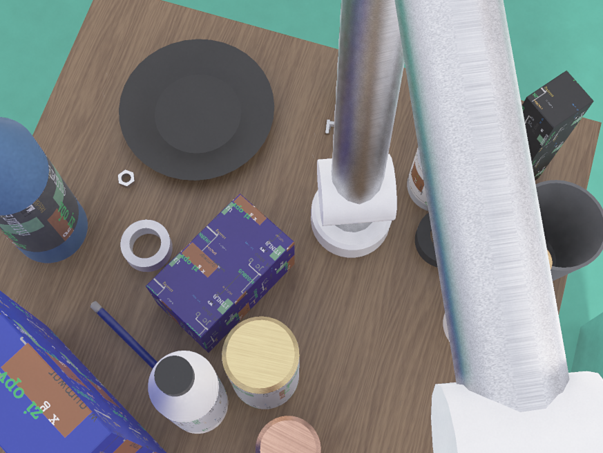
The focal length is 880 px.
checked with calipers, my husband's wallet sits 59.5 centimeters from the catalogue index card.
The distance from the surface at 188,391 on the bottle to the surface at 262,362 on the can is 7.5 centimeters.
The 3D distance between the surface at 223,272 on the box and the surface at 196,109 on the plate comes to 21.8 centimeters.
